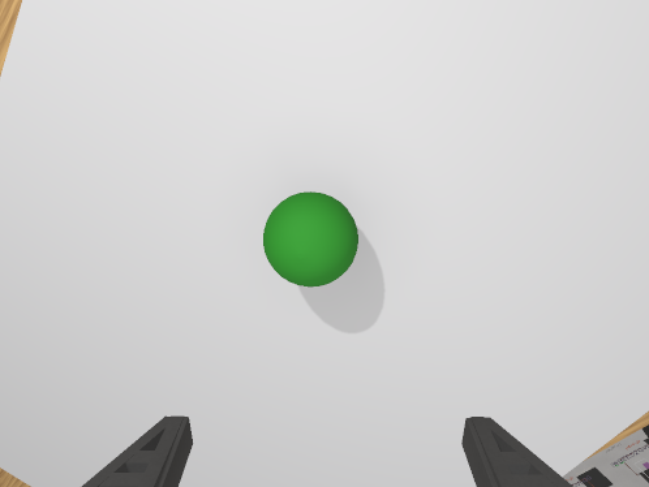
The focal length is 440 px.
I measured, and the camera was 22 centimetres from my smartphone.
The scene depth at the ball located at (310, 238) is 17.9 centimetres.
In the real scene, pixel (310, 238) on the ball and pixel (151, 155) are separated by 10.2 centimetres, point to point.
